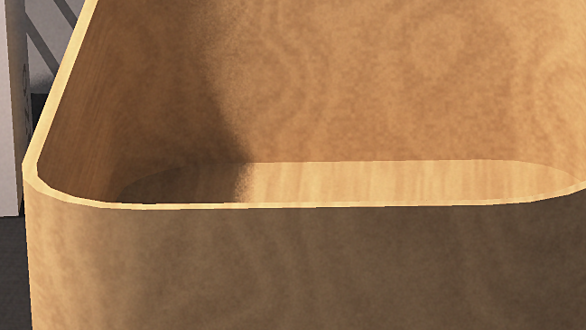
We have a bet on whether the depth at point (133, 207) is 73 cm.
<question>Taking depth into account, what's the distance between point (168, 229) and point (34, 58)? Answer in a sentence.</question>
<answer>As the crow flies, point (168, 229) to point (34, 58) is 37.9 cm.</answer>
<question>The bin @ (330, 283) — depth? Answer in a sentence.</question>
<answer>The range from the camera to the bin @ (330, 283) is 83 cm.</answer>
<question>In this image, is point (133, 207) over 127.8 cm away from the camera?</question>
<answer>No</answer>
